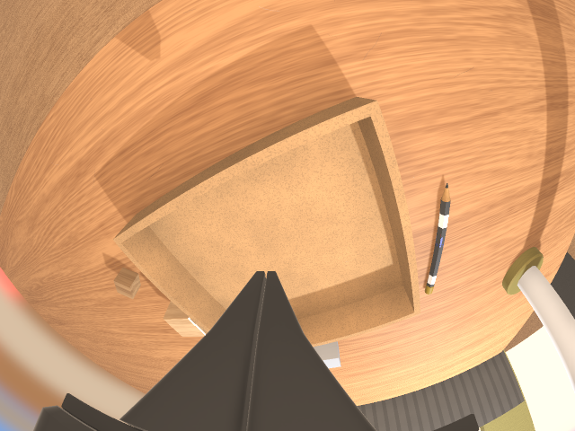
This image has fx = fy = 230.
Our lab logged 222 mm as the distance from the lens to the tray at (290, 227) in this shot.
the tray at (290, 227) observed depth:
222 mm
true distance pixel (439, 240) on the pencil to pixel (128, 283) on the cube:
397 mm
